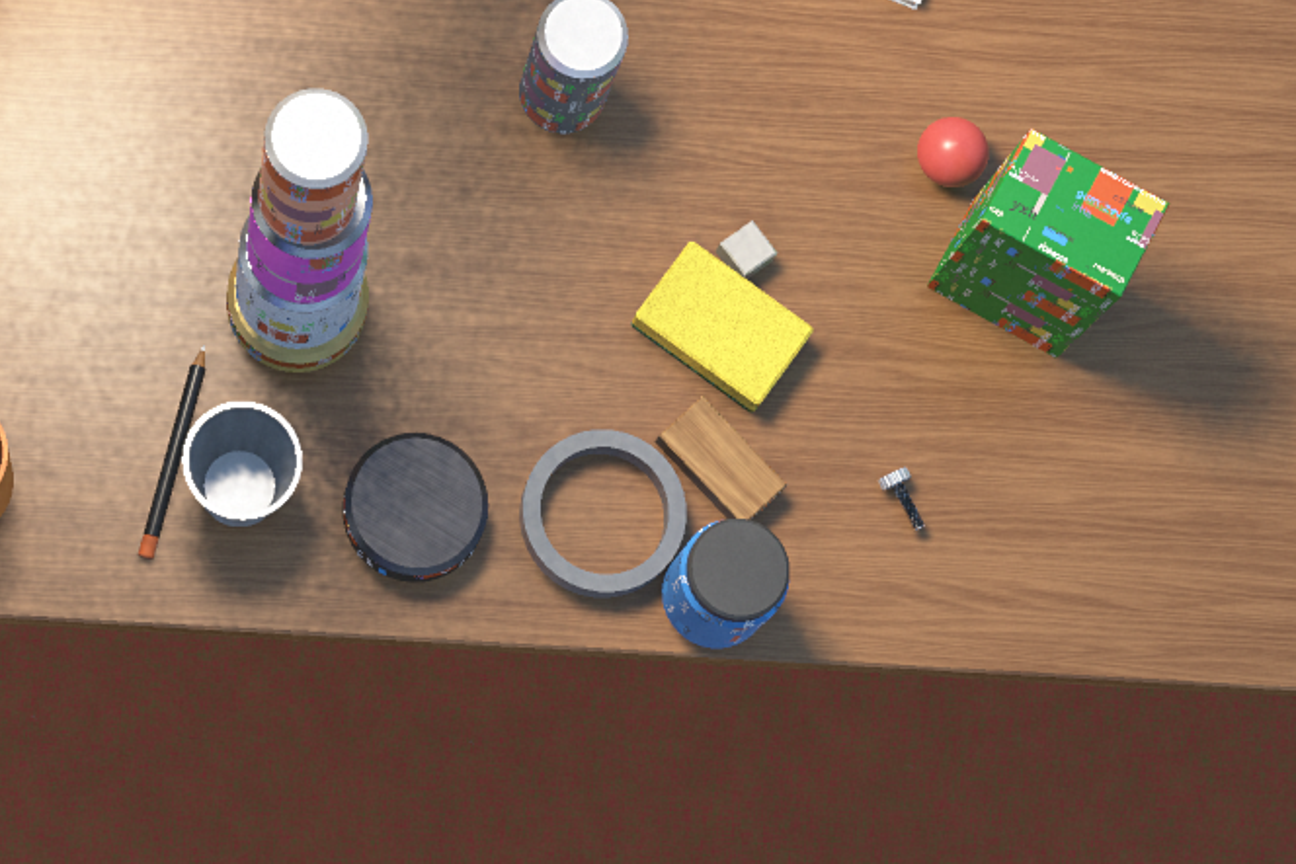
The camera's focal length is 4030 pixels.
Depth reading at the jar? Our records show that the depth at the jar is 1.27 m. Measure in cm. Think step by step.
Distance from the camera ≈ 127.0 cm, as given
So the depth is 127.0 cm.
